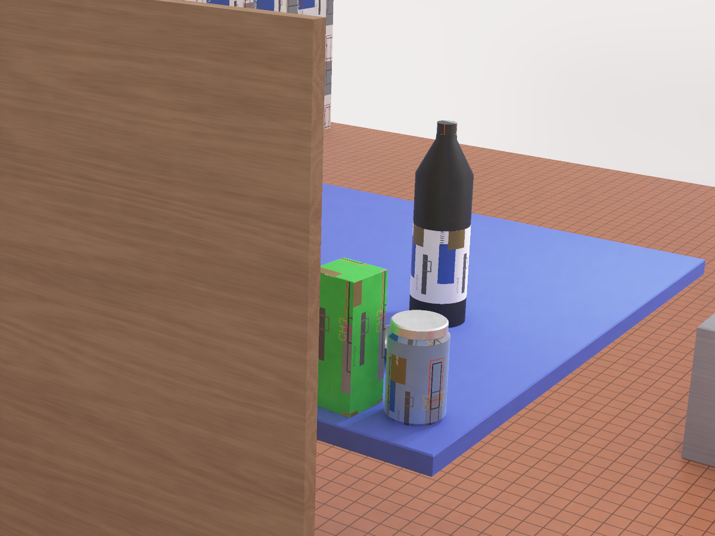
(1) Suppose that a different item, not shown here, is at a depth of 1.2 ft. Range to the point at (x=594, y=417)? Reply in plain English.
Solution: 12.1 ft, roughly.
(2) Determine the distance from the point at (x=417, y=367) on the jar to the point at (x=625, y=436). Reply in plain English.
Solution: About 6.8 ft.
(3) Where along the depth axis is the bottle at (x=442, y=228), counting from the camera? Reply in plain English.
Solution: Around 6.4 ft.
